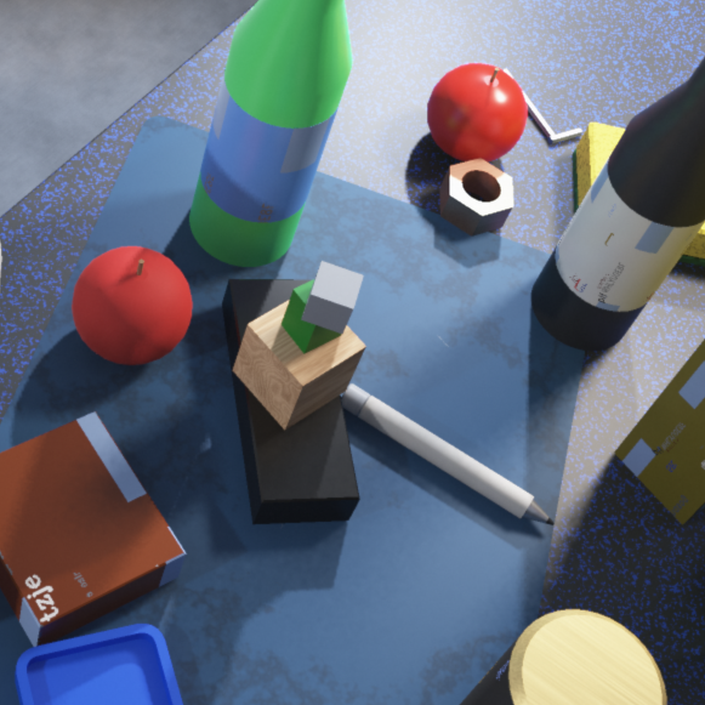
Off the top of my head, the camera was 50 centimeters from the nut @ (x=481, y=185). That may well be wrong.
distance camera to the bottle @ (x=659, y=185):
70.5 centimeters
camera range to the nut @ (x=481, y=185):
85.6 centimeters
